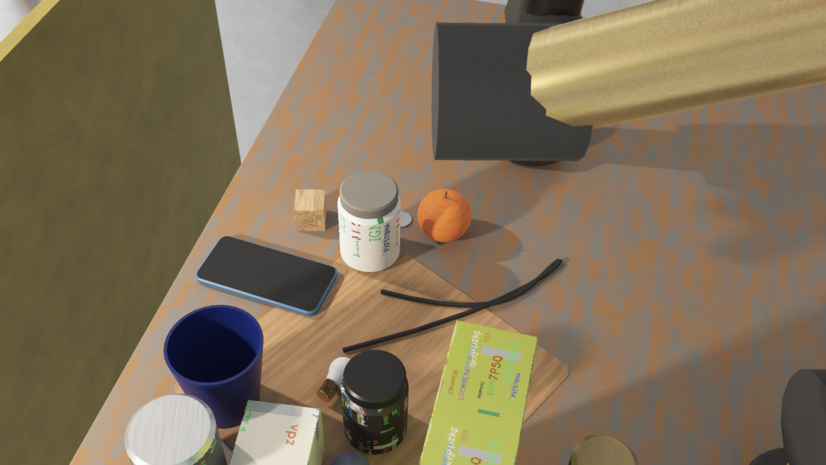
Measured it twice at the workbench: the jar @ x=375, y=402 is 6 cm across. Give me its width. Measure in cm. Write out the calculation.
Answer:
True span ≈ 6.0 cm (your figure)
So the width is 6.0 cm.
